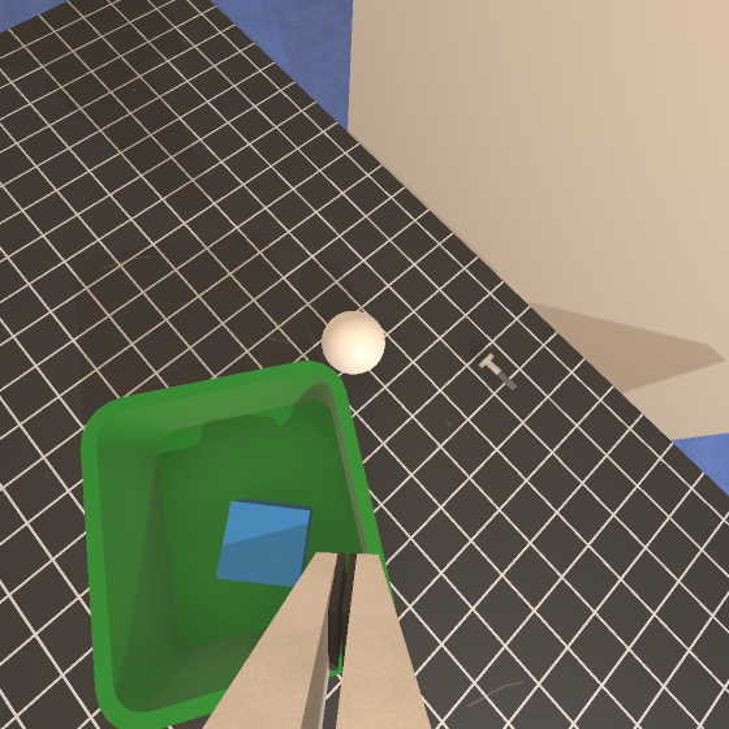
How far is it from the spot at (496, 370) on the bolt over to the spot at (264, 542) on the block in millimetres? About 189 mm
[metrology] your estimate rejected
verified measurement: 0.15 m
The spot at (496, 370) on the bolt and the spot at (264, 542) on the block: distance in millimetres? 150 mm
